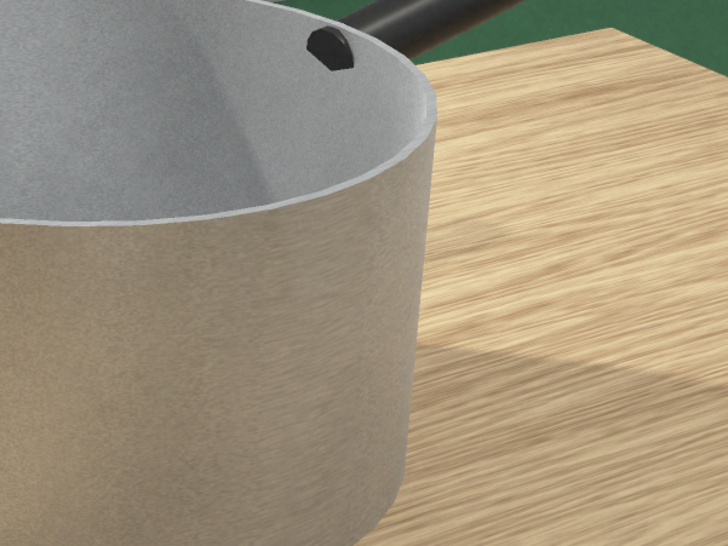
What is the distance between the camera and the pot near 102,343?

595 millimetres.

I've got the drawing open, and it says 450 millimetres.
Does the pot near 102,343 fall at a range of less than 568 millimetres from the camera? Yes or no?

Yes.

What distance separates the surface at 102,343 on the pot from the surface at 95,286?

12 millimetres.

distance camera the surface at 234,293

455 millimetres.

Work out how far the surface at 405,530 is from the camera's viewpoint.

515 millimetres.

